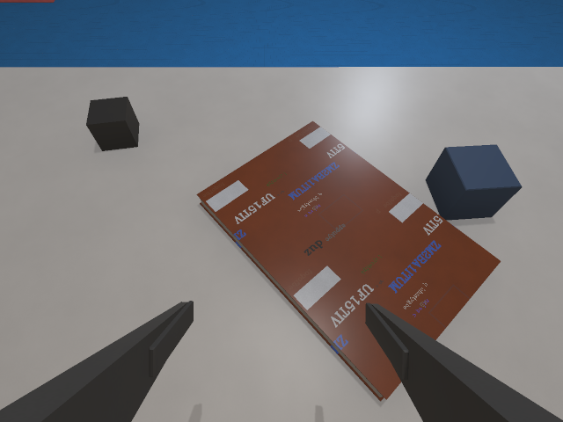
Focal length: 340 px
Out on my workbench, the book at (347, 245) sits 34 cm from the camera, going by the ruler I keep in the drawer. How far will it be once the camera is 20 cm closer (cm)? 14 cm
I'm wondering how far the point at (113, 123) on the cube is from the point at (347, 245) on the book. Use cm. 30 cm
